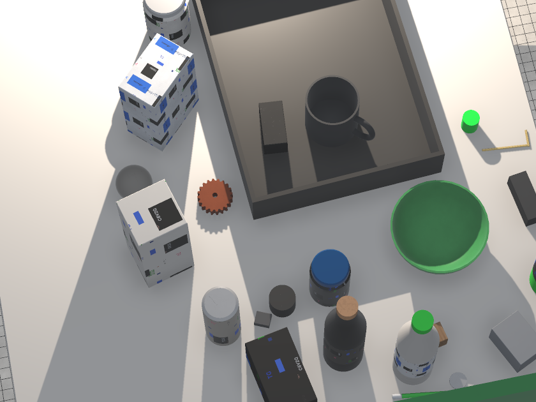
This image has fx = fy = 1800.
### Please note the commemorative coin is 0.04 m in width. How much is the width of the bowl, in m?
~0.15 m

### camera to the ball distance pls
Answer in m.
~2.72 m

